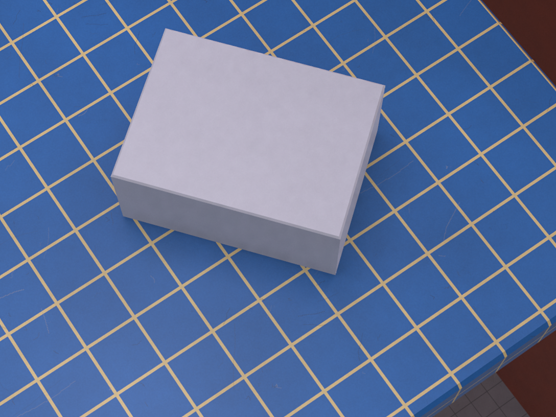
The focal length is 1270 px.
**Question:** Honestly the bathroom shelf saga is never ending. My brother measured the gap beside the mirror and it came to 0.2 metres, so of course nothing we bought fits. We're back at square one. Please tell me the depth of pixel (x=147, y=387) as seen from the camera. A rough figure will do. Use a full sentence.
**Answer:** In camera coordinates, pixel (x=147, y=387) has a depth of 0.52 metres.

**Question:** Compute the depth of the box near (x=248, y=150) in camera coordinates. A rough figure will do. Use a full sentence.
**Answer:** The z-distance from the camera to the box near (x=248, y=150) is 0.51 metres.

